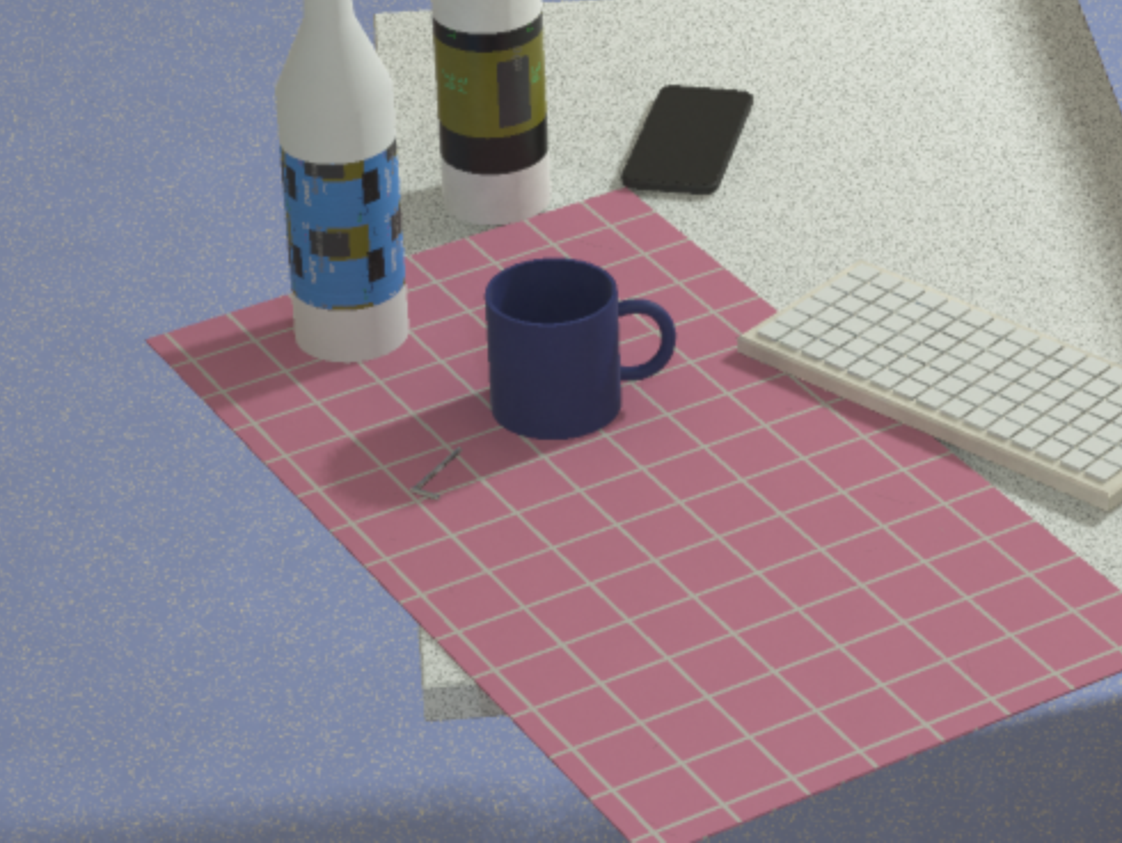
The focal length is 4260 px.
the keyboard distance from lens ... 2.7 meters
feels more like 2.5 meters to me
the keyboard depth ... 2.7 meters
